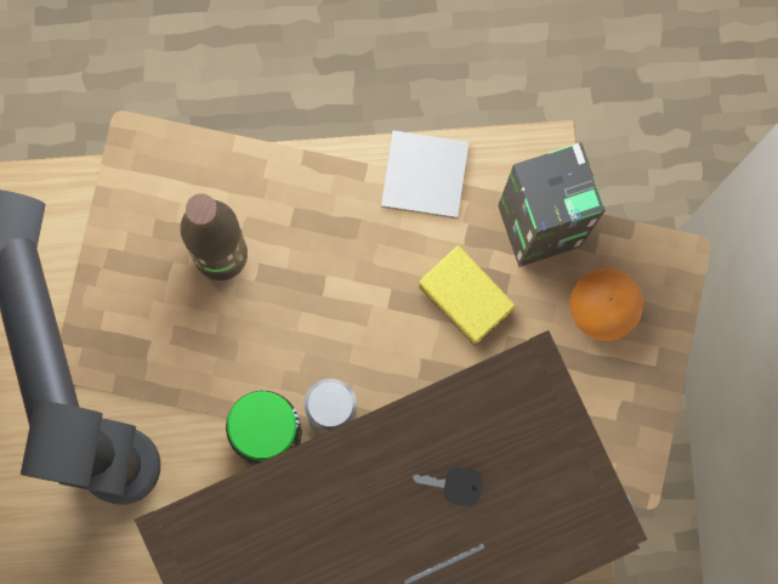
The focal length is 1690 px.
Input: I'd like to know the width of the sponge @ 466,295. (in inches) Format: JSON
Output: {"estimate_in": 2.4}
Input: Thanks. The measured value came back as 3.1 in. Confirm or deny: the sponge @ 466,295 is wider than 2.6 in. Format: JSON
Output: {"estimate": true}
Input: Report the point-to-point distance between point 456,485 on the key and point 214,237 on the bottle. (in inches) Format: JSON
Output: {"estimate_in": 30.4}
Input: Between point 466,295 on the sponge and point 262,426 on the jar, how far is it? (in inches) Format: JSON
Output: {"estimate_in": 13.8}
